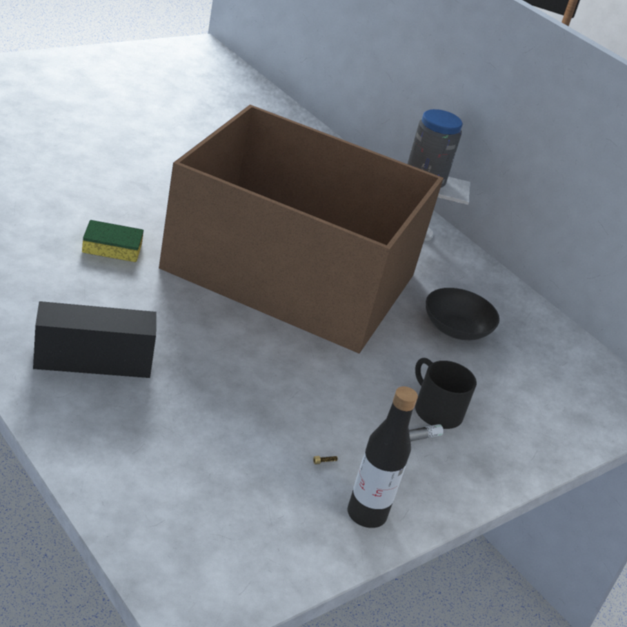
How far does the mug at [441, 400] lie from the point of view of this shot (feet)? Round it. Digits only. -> 6
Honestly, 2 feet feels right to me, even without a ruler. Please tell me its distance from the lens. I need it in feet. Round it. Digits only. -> 6
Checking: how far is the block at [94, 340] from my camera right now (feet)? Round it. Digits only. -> 5
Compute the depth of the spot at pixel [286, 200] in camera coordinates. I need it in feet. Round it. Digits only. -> 7
